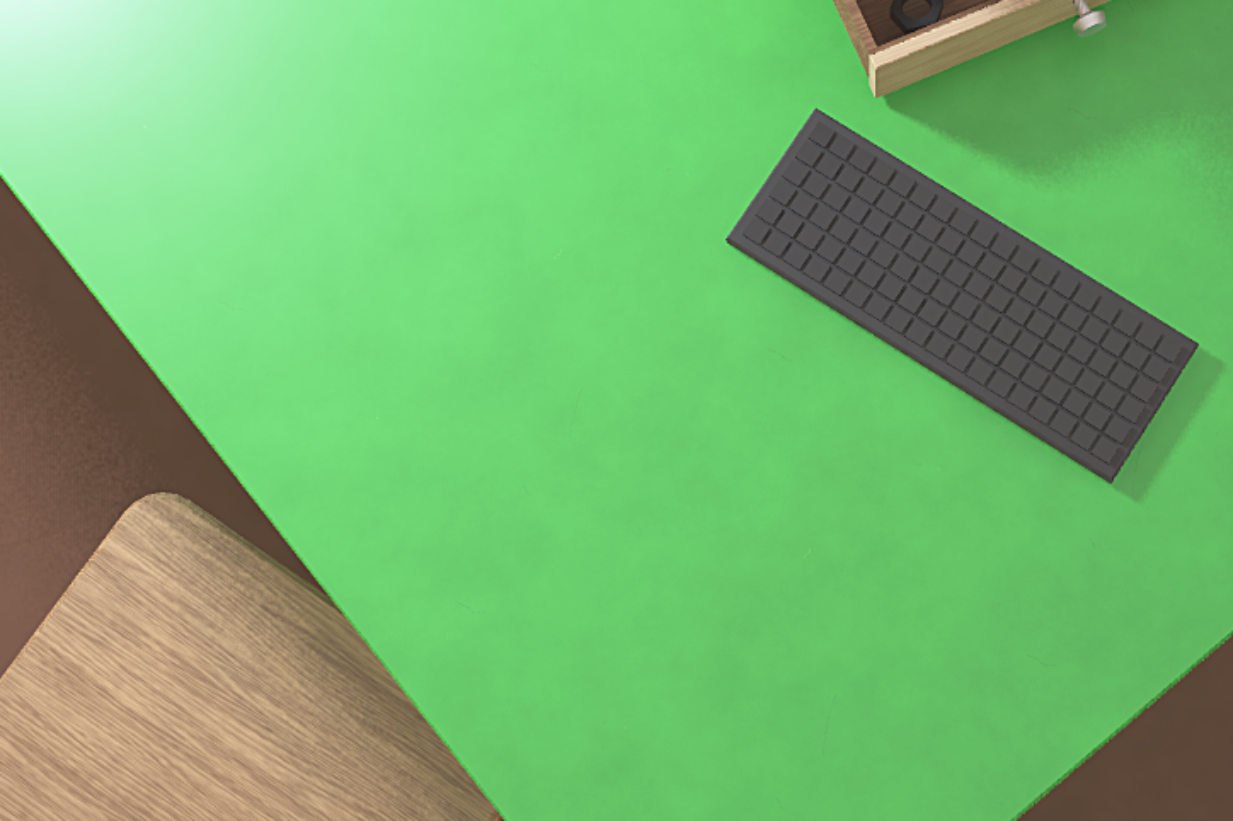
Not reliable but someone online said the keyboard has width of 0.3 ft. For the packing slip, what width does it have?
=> 0.4 ft
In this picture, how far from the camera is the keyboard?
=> 7.9 ft
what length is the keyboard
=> 1.2 ft
